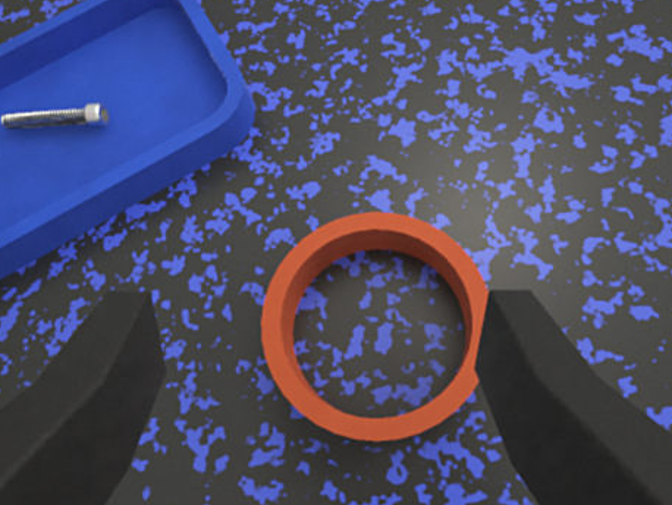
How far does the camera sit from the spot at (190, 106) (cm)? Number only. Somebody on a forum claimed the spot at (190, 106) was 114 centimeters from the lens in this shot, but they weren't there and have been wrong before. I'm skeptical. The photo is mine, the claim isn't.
27
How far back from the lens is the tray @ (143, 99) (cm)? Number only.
28
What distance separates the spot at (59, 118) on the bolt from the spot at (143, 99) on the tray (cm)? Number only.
4
